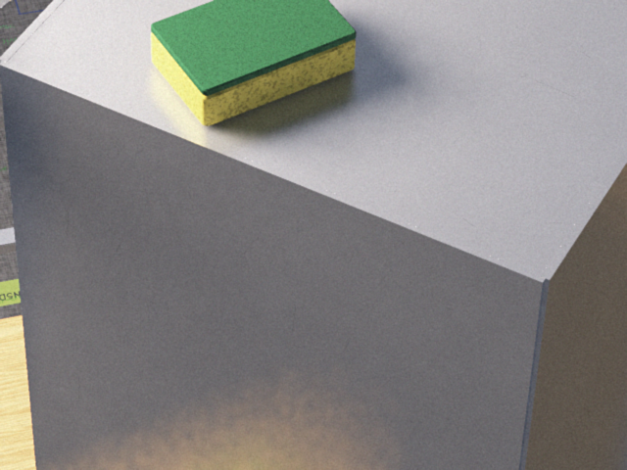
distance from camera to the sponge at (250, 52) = 163 centimeters
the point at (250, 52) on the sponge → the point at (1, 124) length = 238 centimeters
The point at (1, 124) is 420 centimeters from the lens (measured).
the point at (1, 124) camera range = 420 centimeters
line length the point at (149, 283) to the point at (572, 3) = 36 centimeters
